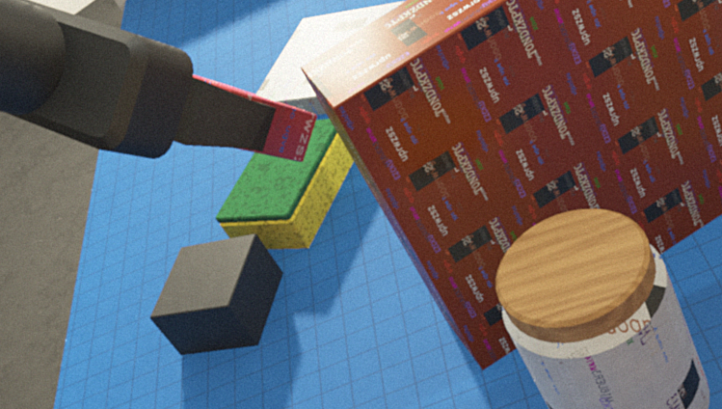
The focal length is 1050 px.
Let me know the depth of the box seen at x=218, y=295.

approximately 0.703 m

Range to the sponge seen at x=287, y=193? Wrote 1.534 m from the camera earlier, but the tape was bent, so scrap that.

approximately 0.766 m

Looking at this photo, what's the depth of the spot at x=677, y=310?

approximately 0.49 m

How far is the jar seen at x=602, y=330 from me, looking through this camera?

approximately 0.461 m

